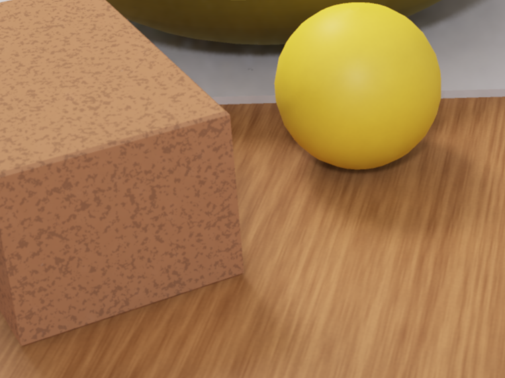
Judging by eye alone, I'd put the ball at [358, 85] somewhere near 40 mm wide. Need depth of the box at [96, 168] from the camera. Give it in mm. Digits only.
308
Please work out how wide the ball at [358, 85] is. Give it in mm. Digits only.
43
